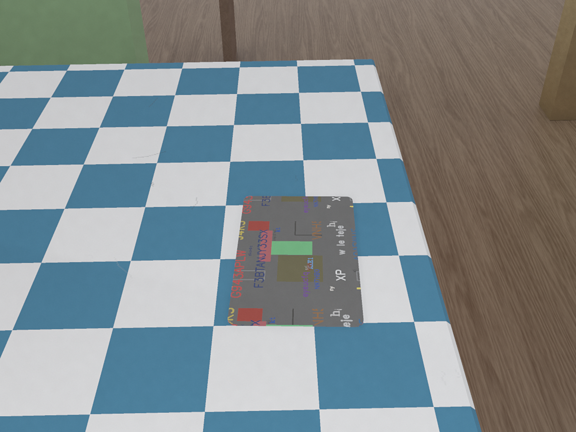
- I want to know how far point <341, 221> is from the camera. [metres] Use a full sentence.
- The distance between the lens and point <341, 221> is 0.303 meters.
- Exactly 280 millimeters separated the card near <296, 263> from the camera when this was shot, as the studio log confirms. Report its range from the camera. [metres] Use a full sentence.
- The z-distance from the camera to the card near <296, 263> is 0.28 meters.
